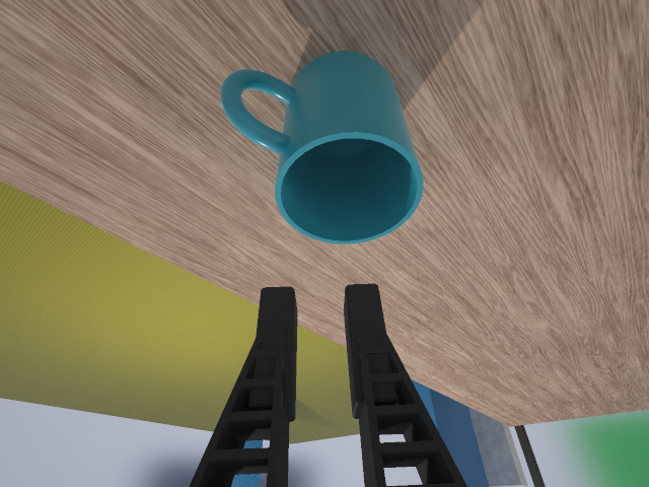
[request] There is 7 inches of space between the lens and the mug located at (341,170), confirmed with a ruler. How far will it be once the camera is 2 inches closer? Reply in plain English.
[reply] It works out to 5 inches.
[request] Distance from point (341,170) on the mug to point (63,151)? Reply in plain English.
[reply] Straight line: 6.3 inches.
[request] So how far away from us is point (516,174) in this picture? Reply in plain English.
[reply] Depth: 7.9 inches.
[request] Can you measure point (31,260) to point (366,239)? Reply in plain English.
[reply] Straight line: 53 inches.
